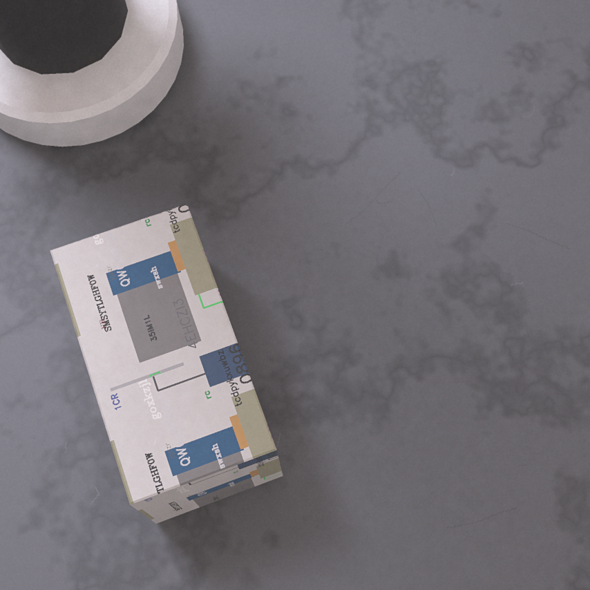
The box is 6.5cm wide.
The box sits 45.5cm from the camera.
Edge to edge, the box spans 6.5cm.
